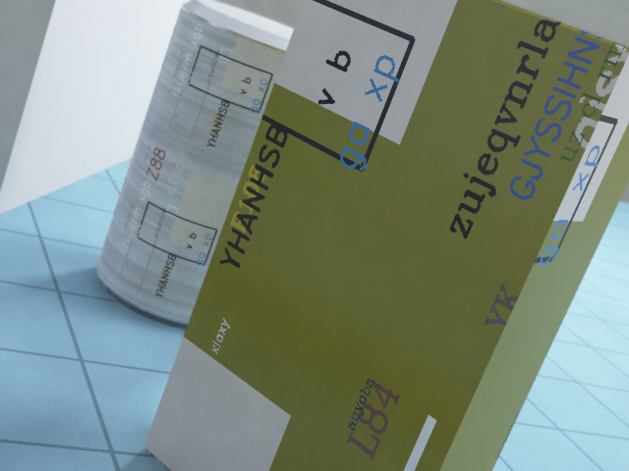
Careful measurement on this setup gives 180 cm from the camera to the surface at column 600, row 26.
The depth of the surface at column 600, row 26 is 180 cm.
